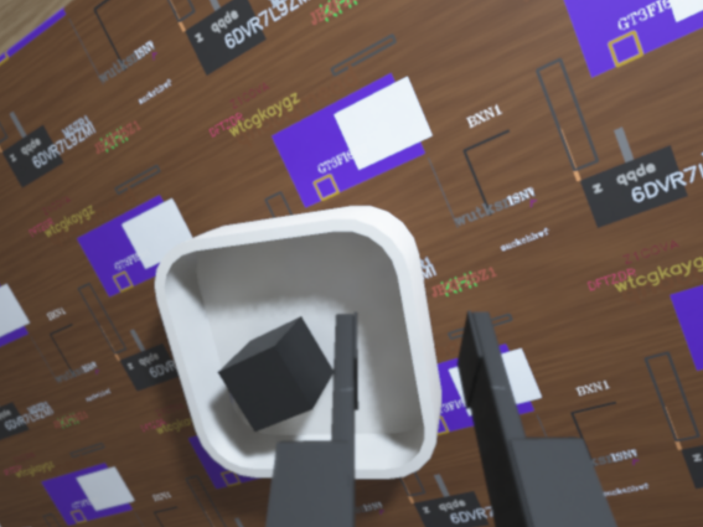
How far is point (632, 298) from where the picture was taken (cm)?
23.8 centimetres
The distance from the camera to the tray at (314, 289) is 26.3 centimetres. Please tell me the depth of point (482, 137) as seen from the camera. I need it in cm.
22.1 centimetres
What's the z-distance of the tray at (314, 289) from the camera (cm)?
26.3 centimetres
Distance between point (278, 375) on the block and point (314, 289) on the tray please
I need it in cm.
5 centimetres
